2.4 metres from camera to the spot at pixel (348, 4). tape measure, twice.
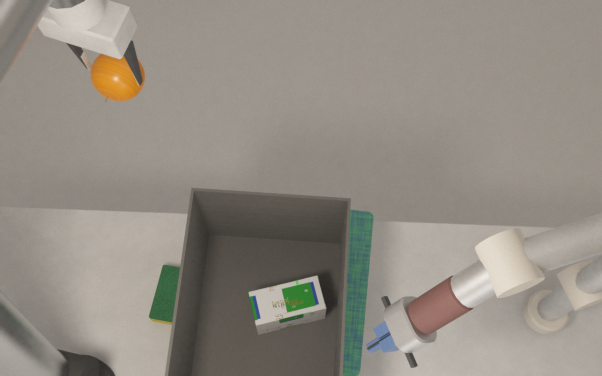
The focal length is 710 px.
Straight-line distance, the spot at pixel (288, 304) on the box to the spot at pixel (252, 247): 0.17 metres.
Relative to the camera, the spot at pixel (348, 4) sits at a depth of 2.4 metres.
